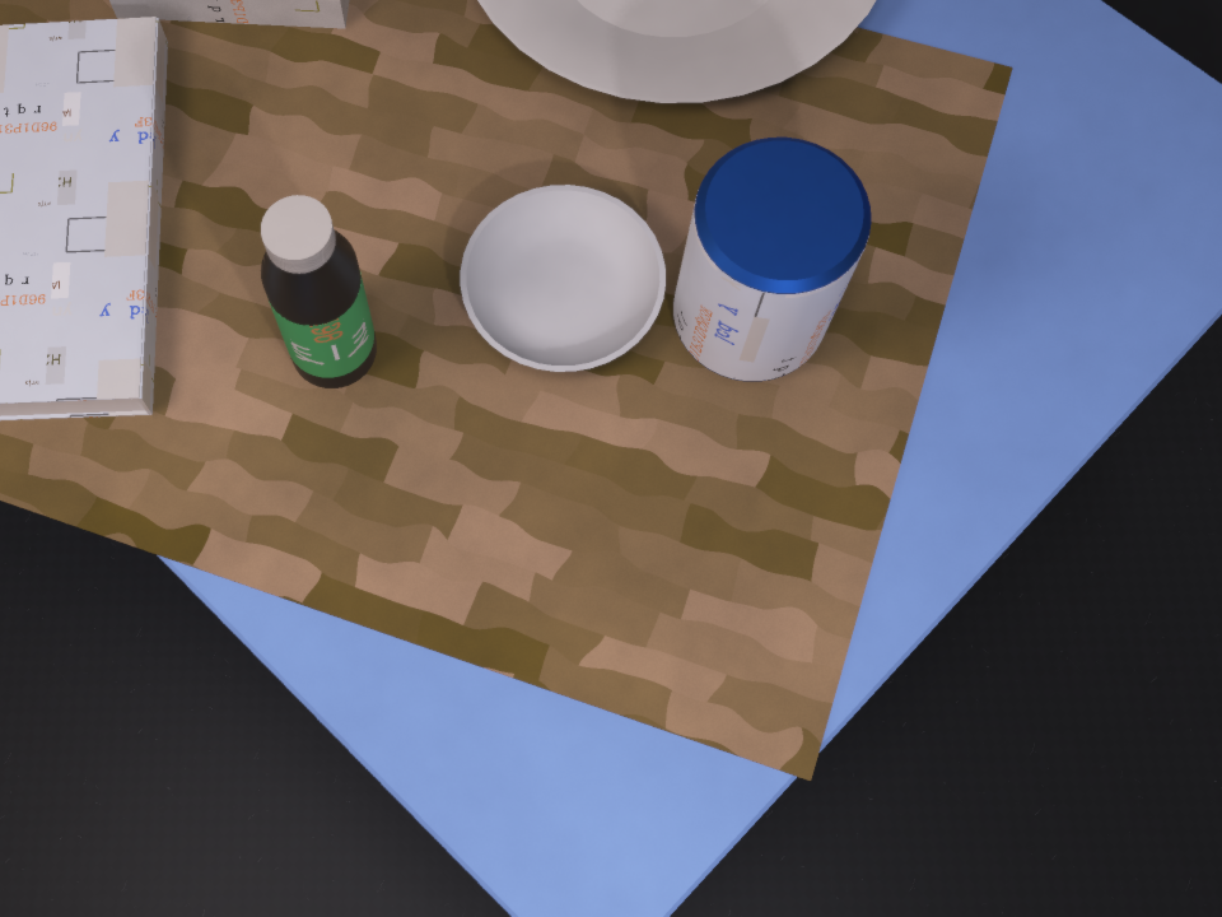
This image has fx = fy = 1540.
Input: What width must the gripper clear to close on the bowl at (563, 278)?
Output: approximately 9.9 cm
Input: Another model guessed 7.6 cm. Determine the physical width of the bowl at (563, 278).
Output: approximately 9.9 cm
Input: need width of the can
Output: approximately 7.2 cm
